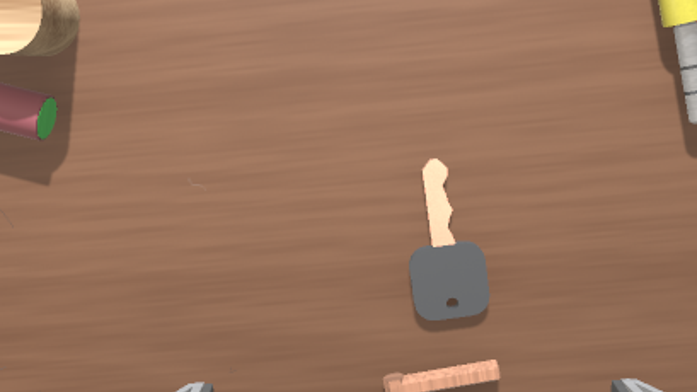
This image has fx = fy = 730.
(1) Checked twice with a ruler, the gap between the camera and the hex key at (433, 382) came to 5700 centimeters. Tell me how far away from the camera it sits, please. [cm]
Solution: Roughly 23.6 centimeters. The 5700 centimeters figure must have the wrong number or unit.
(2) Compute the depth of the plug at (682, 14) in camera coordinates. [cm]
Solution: Around 21.1 centimeters.
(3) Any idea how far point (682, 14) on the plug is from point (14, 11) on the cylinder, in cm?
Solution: Just about 18.6 centimeters.
